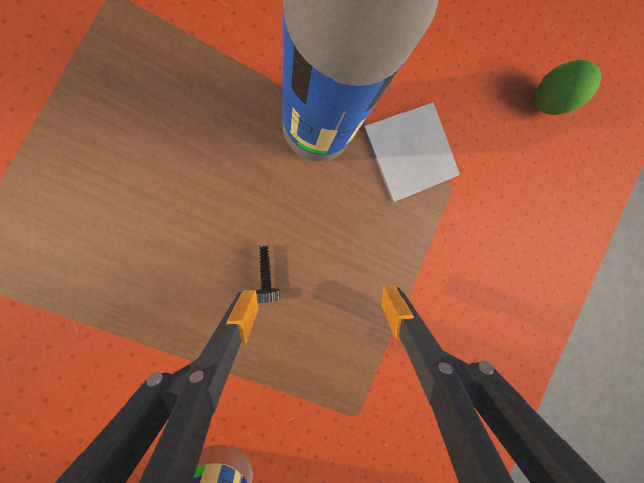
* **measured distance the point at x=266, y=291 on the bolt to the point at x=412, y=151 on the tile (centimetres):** 16
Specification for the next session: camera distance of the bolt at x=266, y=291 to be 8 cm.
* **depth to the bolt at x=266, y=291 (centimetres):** 17
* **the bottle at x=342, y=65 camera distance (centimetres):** 9
